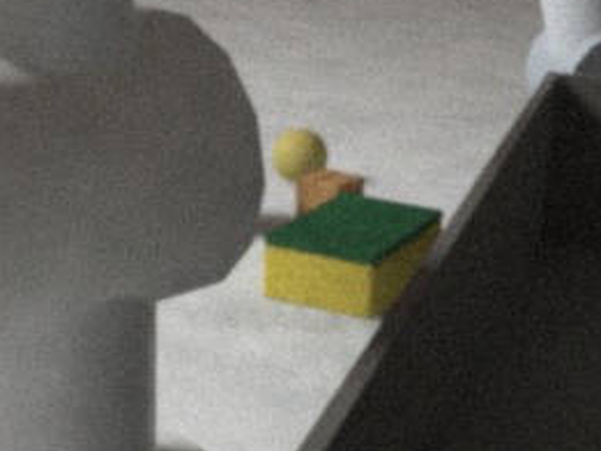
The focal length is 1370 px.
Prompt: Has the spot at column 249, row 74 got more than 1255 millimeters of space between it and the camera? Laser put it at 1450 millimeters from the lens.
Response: yes

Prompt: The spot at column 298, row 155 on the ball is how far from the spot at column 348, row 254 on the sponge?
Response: 261 millimeters

